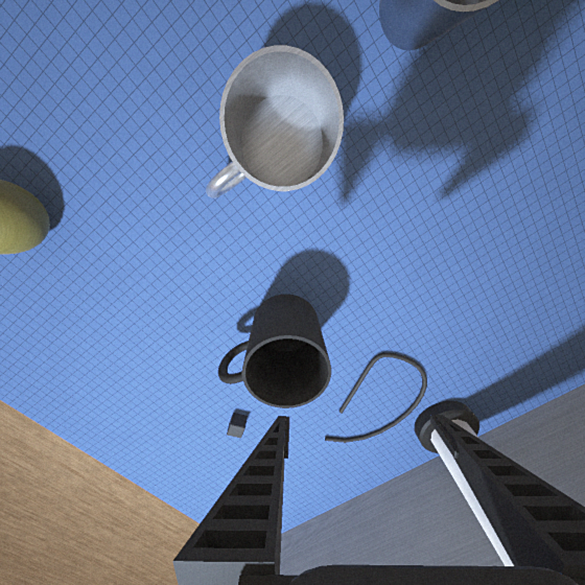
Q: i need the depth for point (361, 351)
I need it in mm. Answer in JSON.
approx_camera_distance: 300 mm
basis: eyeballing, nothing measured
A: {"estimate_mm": 339}
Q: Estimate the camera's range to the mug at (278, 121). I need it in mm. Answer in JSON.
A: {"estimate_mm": 236}
